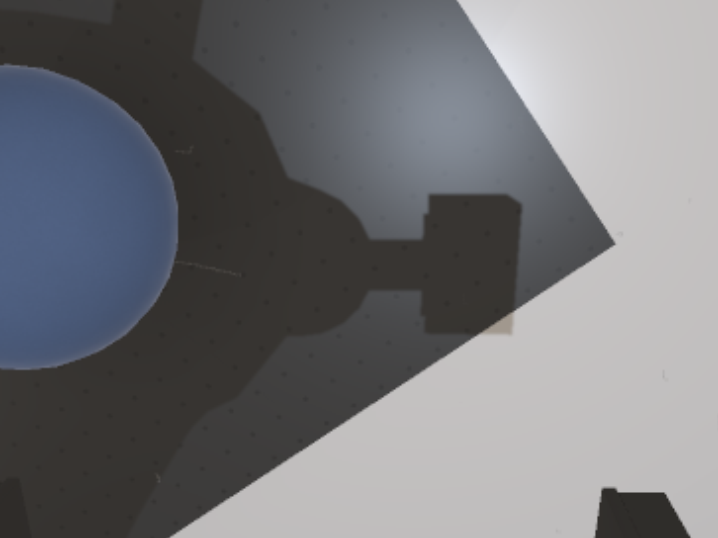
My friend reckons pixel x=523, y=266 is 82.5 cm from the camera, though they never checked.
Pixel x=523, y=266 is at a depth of 20.1 cm.
